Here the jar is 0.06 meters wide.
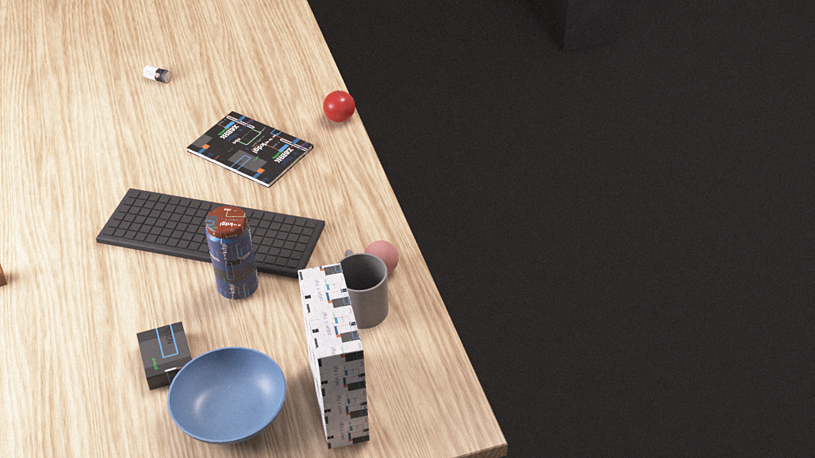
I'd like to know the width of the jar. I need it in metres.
0.06 meters.
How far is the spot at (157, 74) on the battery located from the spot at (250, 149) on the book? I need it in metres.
0.28 meters.
